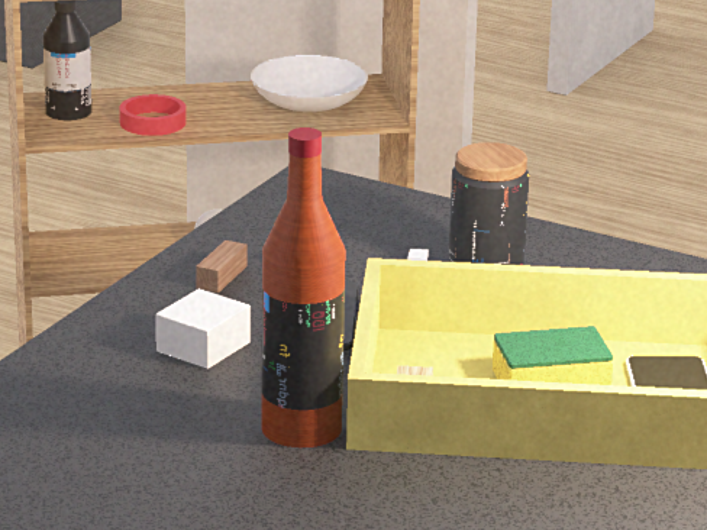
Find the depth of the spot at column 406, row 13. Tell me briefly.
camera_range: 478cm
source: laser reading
478cm from the camera.
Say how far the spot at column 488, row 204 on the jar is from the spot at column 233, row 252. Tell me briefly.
It comes to 36cm.
